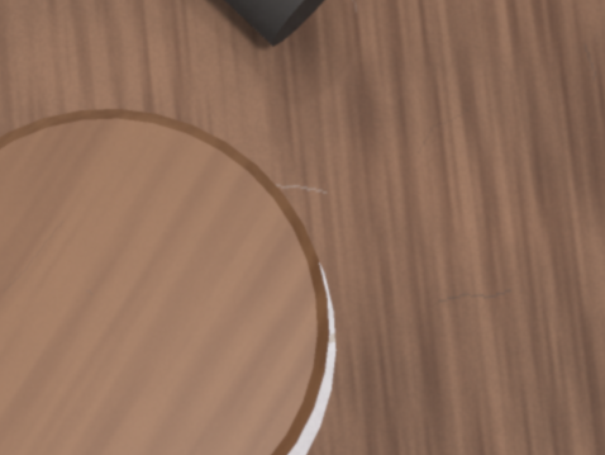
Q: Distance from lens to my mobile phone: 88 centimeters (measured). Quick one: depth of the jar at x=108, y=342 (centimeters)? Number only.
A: 29.8
